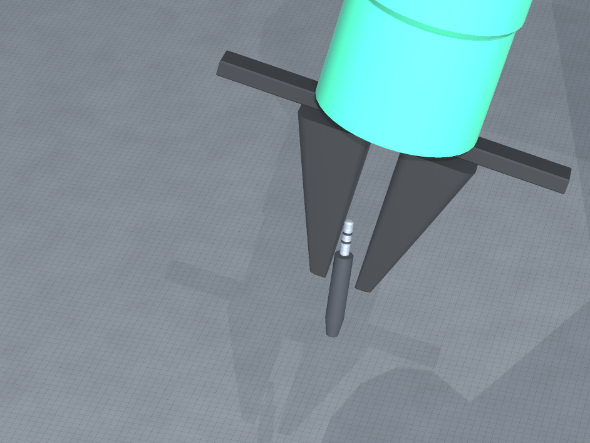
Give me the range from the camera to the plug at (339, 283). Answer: 81.1 cm.
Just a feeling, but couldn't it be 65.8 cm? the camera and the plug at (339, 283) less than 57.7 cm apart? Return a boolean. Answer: False
